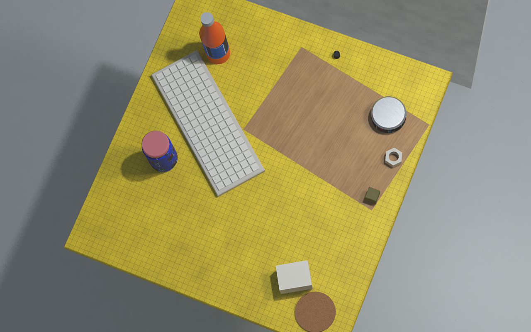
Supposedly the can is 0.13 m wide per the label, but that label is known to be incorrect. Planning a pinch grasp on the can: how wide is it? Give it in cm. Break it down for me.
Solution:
Depth ≈ 320.1 cm
Edge pixels: (371, 114), (405, 114)
Size in the image = 405 − 371 = 34 px
Focal length ≈ 1330 px
Real size = depth × size in the image ÷ focal length = 320.1 × 34 ÷ 1330 = 8.2 cm
